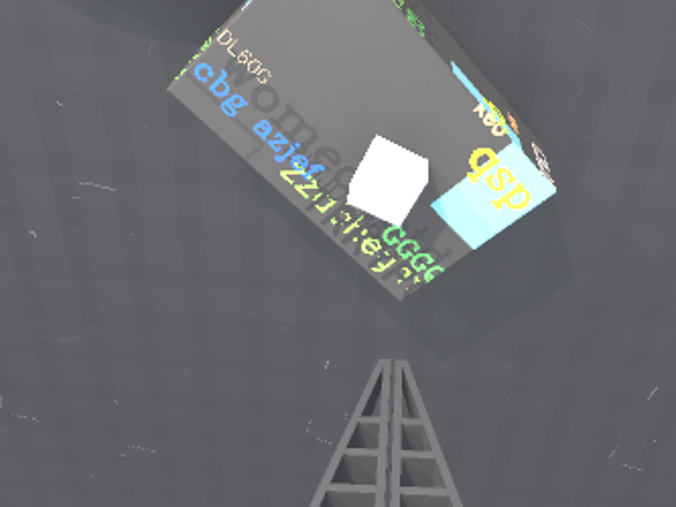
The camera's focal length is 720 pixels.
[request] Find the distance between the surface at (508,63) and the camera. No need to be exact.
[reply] Close to 0.28 metres.
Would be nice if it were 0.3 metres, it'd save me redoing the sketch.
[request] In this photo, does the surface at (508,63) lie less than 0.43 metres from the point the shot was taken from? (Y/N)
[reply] Y.
